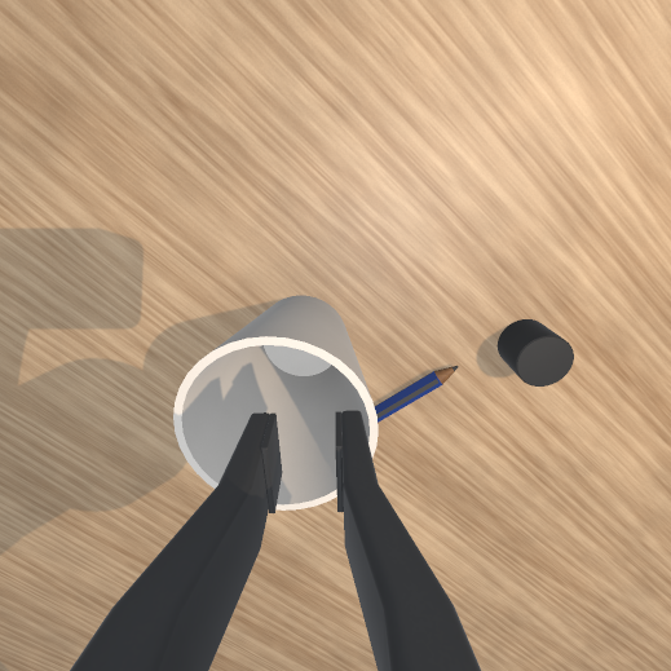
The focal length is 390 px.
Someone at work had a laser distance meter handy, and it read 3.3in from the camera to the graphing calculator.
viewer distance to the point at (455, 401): 9.3in
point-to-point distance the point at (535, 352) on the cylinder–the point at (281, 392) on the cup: 5.3in
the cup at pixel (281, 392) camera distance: 8.3in
